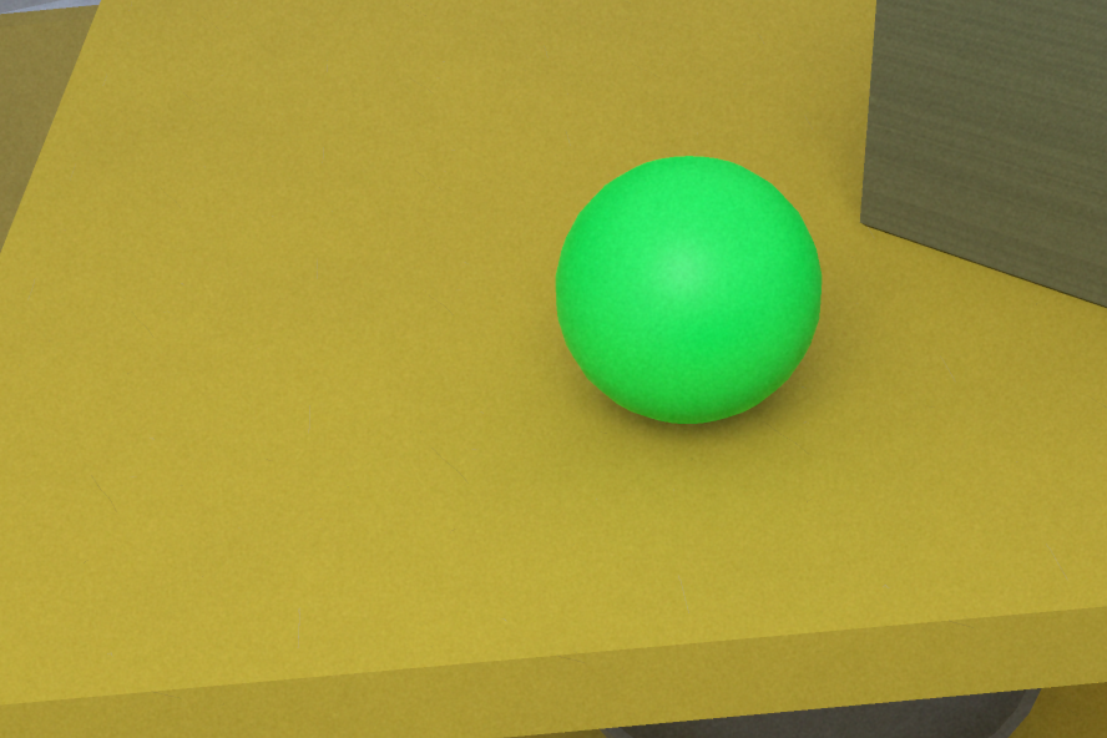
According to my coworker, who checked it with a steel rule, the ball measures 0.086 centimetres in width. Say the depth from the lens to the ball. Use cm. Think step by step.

0.086 centimetres can't be right, so I'll go by the picture.
Real size ~ 3.8 cm
Edges: (594, 384), (782, 195)
Size in pixels = sqrt((782 - 594)**2 + (384 - 195)**2) = 267 px
Focal length ~ 1670 px
Depth = focal length * real size / size in pixels = 1670 * 3.8 / 267 = 23.8 cm
